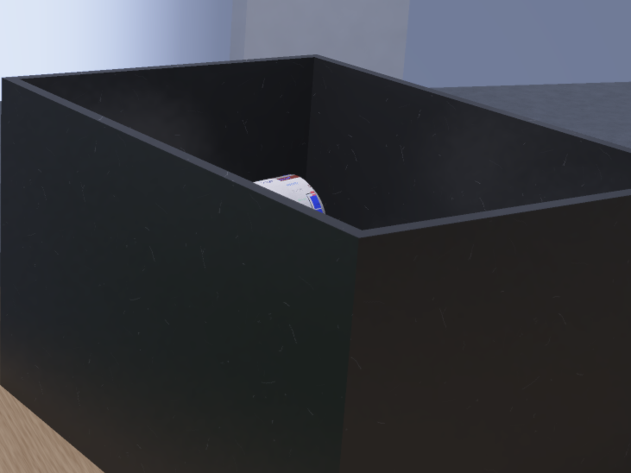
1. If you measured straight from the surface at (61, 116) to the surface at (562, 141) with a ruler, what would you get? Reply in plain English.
Just about 30.6 centimetres.
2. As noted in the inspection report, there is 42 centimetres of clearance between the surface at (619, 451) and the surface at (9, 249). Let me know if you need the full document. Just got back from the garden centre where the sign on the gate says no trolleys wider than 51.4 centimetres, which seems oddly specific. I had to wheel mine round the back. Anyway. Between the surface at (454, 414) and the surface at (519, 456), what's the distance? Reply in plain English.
6 centimetres
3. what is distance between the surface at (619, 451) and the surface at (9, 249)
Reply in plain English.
The stated value is 42 centimetres.
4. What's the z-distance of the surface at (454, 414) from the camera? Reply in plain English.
The depth is 74.6 centimetres.
